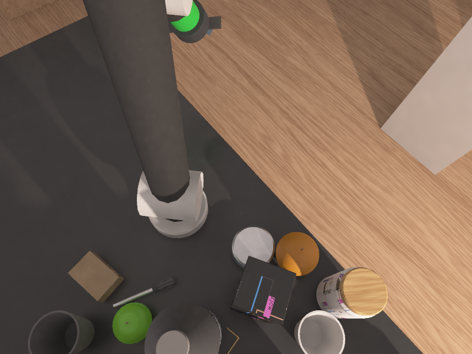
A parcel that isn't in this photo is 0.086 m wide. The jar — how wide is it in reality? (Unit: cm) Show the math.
Depth ≈ 49.0 cm
Edge pixels: (351, 267), (352, 317)
Apparent span = √((352 - 351)² + (317 - 267)²) = 50 px
Focal length ≈ 310 px
True span = depth · apparent span / focal length = 49.0 · 50 / 310 = 7.9 cm
